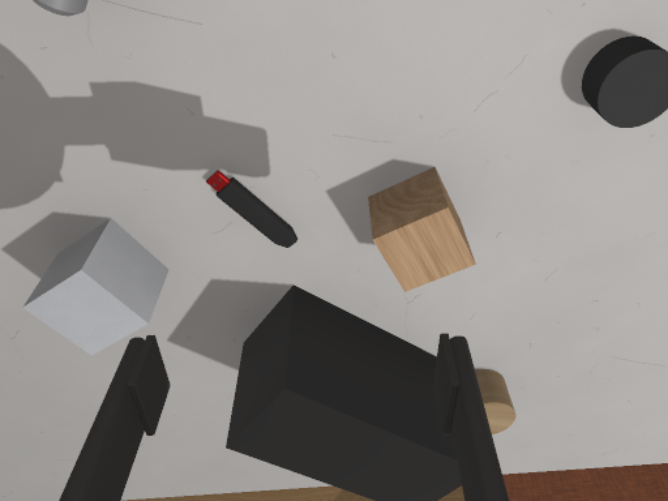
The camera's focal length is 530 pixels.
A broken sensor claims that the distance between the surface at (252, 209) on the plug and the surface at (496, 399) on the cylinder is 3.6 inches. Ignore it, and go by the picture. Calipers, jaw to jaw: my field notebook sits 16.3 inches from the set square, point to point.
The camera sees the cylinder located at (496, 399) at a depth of 11.5 inches.
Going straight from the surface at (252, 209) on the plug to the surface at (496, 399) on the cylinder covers 6.8 inches.
